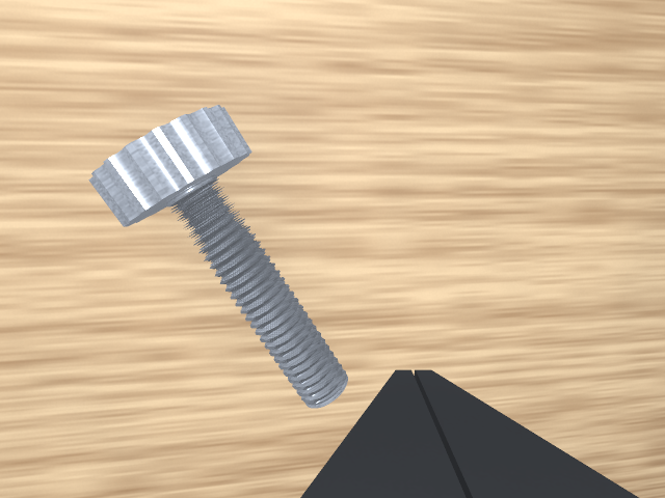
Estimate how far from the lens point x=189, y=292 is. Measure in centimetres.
16.5 cm.
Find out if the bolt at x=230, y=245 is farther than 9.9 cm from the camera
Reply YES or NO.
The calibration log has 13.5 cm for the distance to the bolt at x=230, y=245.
YES.
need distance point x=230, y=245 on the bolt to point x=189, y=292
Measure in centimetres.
4.3 cm.
